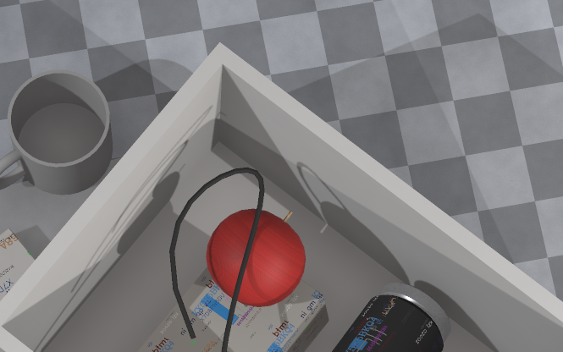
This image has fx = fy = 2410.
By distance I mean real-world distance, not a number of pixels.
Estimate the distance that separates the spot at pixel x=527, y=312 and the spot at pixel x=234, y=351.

0.25 m

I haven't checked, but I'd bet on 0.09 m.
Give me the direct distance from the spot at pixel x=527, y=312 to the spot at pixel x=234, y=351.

0.25 m

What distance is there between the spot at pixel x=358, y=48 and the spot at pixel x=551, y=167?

0.2 m

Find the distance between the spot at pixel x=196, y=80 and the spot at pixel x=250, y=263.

0.16 m

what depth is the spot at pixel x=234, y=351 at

2.01 m

